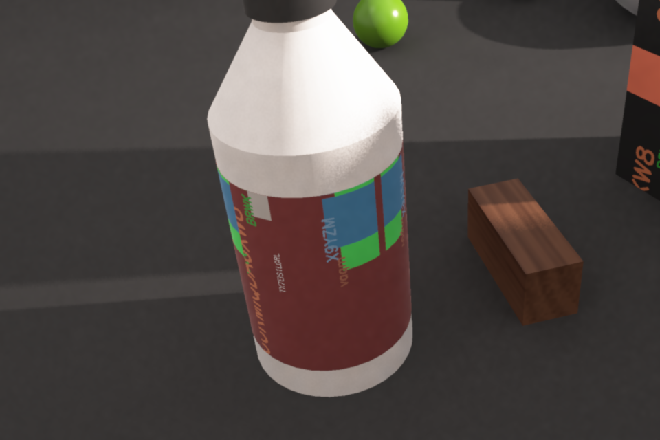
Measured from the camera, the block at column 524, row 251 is 13 inches away.
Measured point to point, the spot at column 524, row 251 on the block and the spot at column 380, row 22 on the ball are 10.7 inches apart.
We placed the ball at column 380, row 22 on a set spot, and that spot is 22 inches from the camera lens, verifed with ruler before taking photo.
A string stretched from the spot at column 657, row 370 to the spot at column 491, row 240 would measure 3.5 inches.
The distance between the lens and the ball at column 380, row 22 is 22 inches.
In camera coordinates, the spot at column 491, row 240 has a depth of 14.1 inches.
